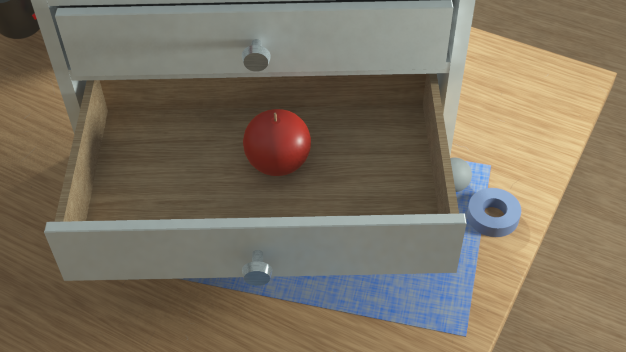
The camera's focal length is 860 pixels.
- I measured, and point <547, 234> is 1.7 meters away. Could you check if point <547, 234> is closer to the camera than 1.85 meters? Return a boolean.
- True
